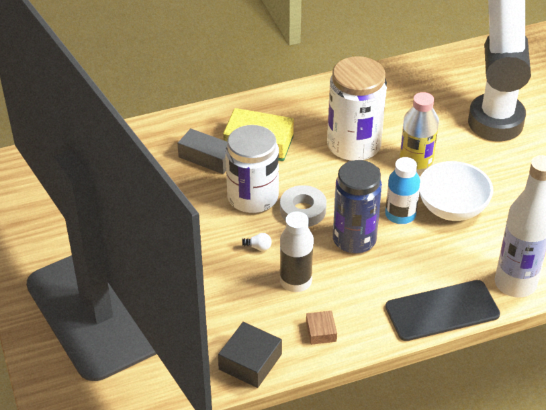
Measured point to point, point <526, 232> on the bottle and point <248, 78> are 1.64 m apart.
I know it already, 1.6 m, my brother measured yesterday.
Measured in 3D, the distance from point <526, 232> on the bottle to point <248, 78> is 1.6 m.
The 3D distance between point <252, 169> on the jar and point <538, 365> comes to 1 m.
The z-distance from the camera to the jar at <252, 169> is 1.62 m.
